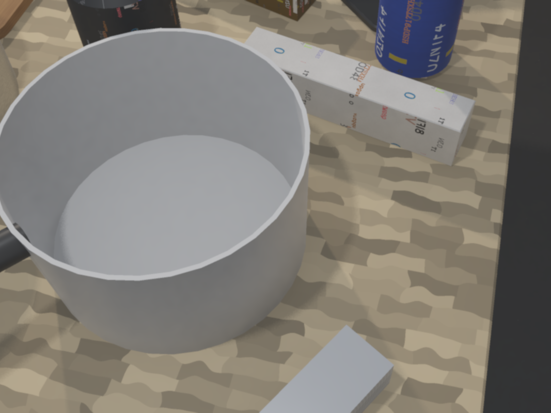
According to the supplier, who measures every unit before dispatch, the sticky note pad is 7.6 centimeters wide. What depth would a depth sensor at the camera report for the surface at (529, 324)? about 138.9 centimeters
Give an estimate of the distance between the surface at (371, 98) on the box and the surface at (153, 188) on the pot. about 18.5 centimeters
